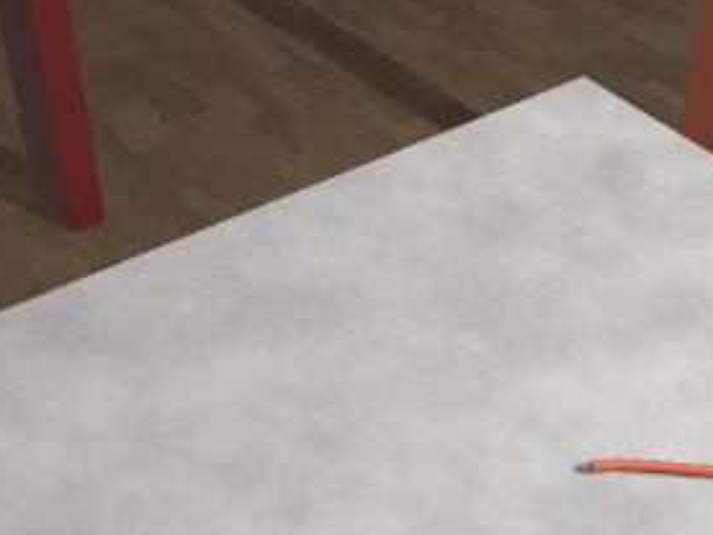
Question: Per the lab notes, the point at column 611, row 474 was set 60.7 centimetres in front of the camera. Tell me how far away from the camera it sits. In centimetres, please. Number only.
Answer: 60.7

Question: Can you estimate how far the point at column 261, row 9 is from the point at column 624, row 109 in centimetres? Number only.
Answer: 201.8

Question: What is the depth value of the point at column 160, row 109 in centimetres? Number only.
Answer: 248.3

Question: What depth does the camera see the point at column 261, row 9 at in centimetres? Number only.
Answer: 279.1

